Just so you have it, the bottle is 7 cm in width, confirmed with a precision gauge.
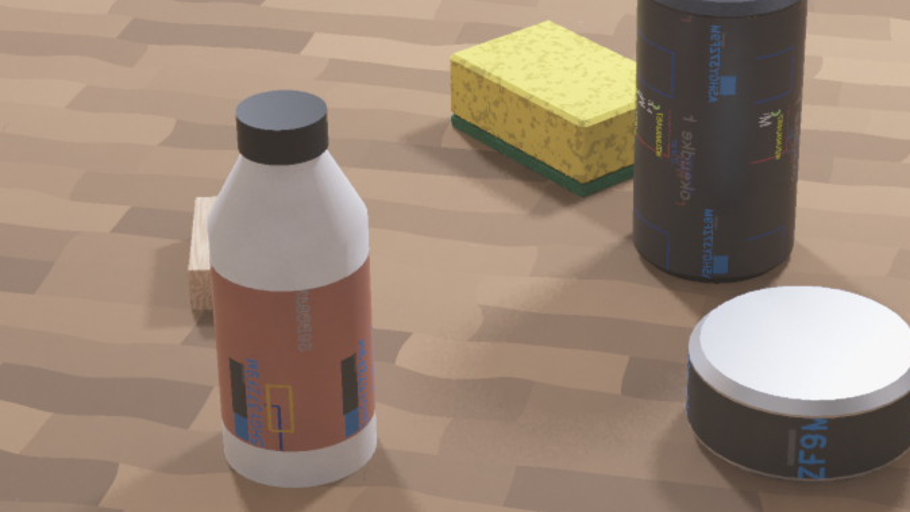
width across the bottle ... 7 cm.
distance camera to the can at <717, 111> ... 124 cm.
